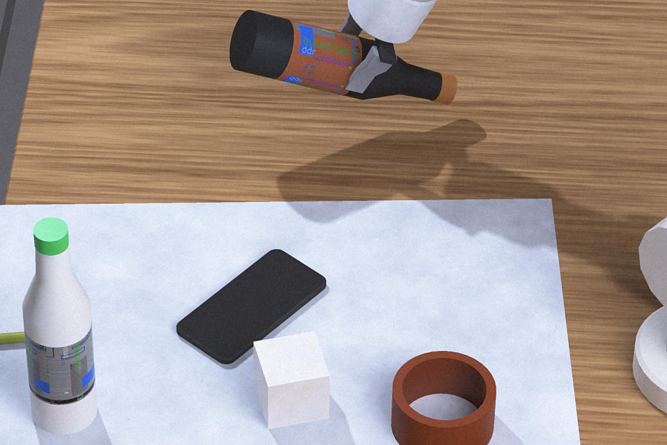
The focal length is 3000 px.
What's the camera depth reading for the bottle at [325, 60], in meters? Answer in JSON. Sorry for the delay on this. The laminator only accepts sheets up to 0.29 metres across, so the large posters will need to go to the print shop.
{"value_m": 2.91}
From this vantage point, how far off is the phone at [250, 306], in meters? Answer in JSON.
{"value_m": 2.82}
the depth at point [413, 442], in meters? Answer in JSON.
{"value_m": 2.69}
